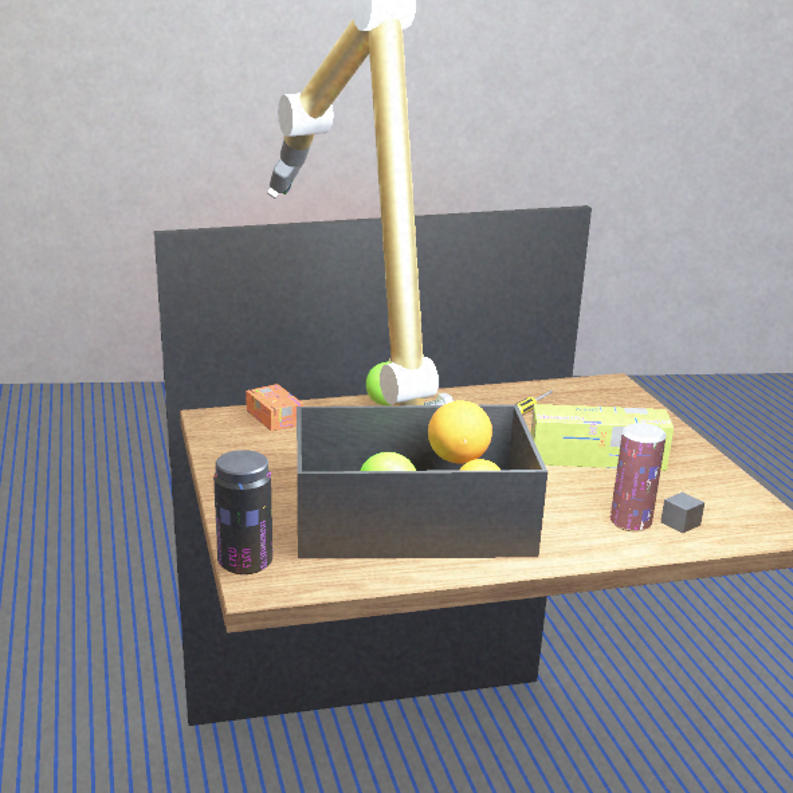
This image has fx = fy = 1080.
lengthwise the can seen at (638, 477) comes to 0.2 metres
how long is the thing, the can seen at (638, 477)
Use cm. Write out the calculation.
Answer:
True size ~ 20.0 cm (given)
No estimate is needed, so the answer is 20.0 cm.
